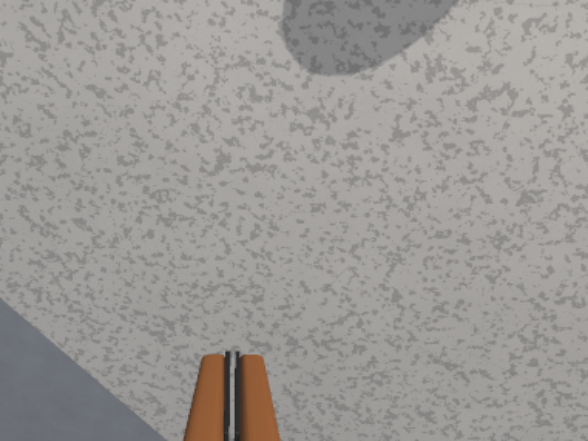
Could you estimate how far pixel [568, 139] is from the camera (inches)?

10.2

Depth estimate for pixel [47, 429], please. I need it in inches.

63.5

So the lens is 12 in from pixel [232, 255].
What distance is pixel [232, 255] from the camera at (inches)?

12

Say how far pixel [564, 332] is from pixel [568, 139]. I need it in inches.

3.1

